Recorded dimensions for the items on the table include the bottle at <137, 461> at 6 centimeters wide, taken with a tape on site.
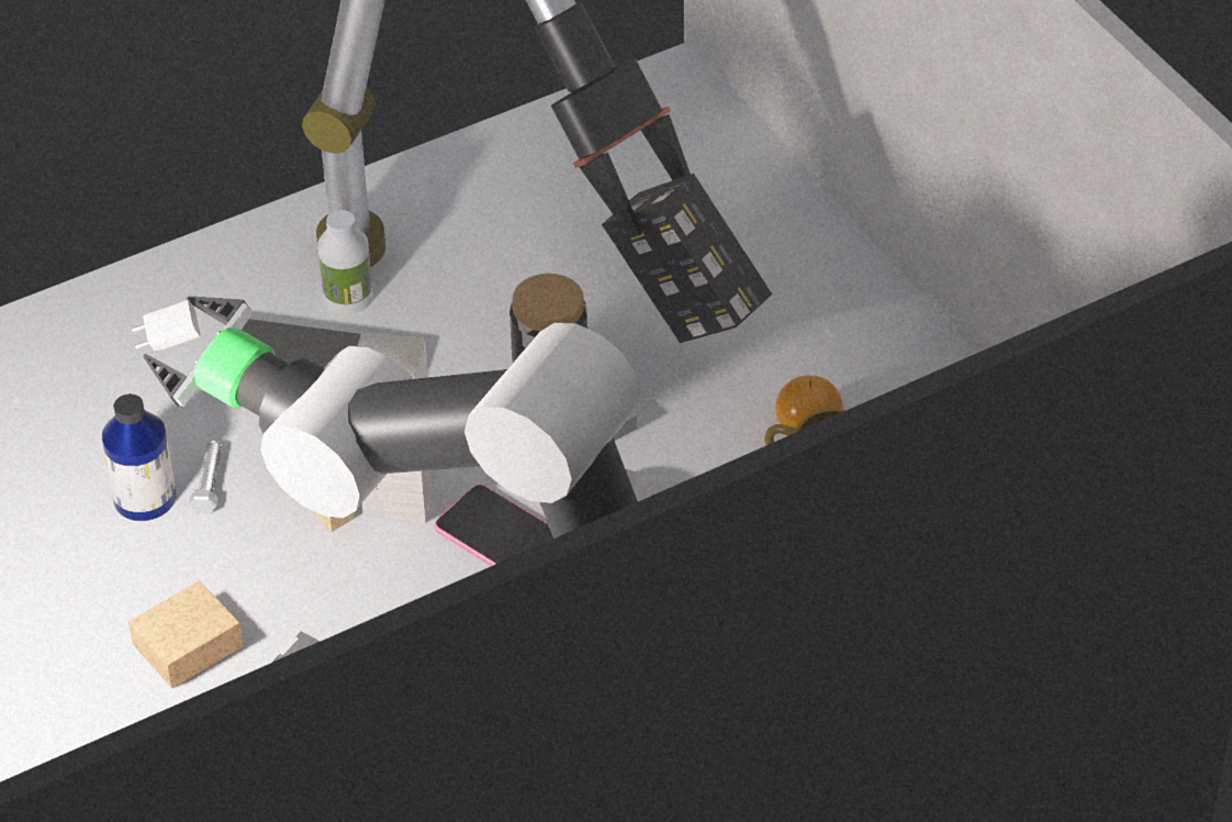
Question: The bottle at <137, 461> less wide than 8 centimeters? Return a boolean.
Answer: true

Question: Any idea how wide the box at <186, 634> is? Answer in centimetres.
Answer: 9 centimeters wide.

